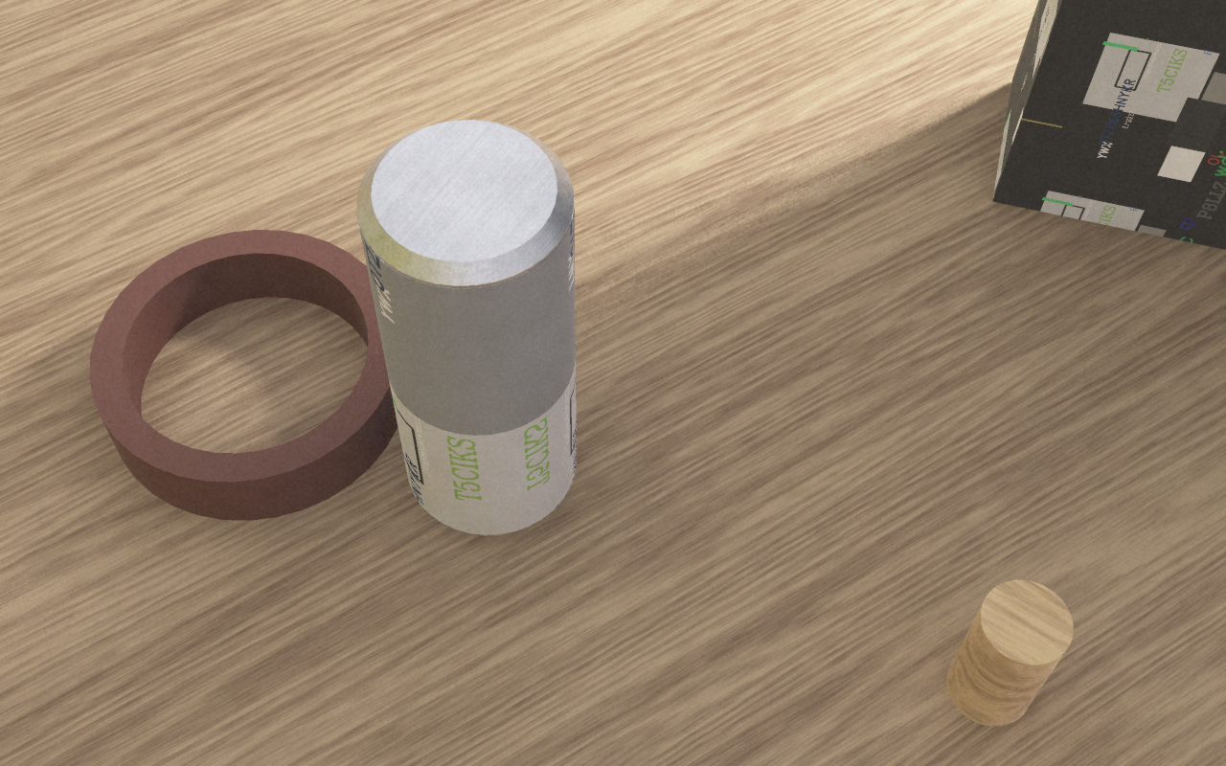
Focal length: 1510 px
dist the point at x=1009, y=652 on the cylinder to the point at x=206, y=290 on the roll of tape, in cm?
about 27.9 centimeters

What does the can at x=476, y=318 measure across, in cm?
about 5.1 centimeters

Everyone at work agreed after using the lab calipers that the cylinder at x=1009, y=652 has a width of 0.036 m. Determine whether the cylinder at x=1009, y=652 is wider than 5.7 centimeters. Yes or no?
no

